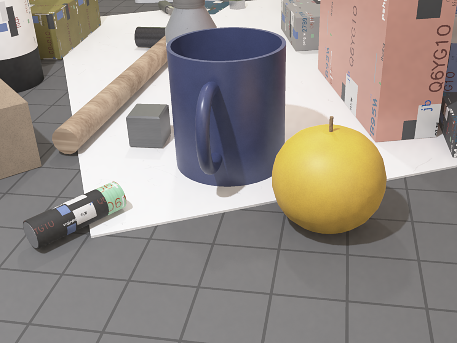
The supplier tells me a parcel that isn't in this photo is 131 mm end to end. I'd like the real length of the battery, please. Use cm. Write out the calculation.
Distance from the camera ≈ 39.8 cm
Edge pixels: (26, 236), (123, 191)
Span in pixels = √((123 - 26)² + (236 - 191)²) = 107 px
Focal length ≈ 580 px
Actual span = distance from the camera × span in pixels / focal length = 39.8 × 107 / 580 = 7.3 cm
